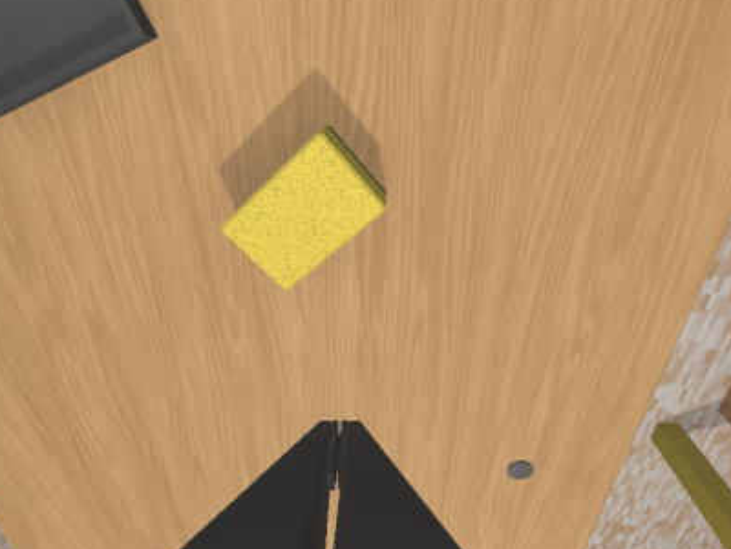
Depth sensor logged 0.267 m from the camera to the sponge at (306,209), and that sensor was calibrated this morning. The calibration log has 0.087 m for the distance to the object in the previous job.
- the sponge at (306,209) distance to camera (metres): 0.267
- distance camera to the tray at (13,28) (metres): 0.264
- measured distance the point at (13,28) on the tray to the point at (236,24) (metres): 0.133
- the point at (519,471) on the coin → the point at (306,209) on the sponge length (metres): 0.335
